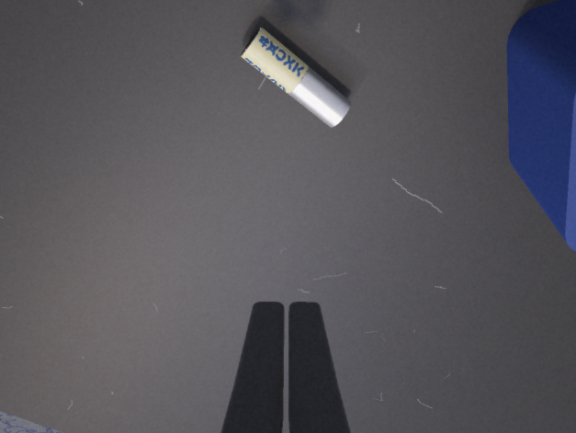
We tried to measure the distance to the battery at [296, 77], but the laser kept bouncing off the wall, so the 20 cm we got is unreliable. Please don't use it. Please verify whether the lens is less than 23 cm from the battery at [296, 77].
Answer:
Yes.
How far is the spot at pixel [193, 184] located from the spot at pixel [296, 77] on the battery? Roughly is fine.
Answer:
Approximately 8 cm.
